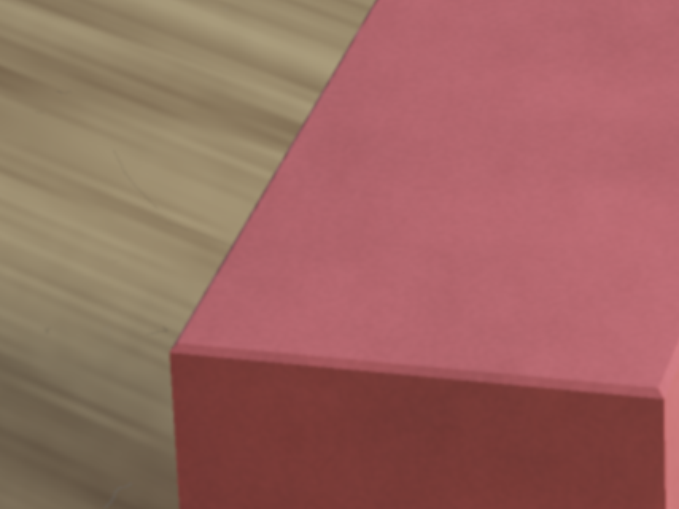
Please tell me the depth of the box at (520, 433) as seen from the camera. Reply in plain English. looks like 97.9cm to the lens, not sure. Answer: Looks like 60.6cm.
